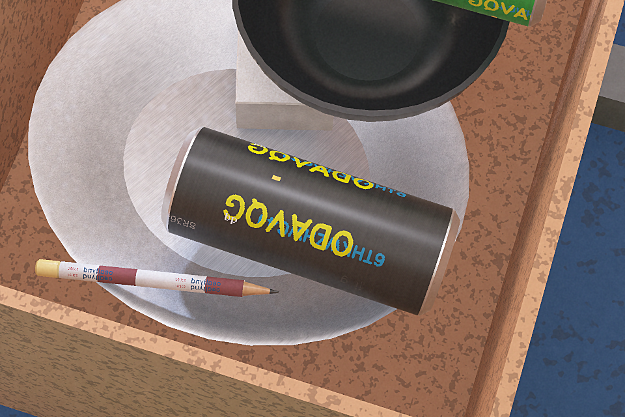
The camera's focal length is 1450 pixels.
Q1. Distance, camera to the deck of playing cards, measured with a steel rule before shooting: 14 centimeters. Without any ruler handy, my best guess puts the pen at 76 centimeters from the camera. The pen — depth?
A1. 67.3 centimeters

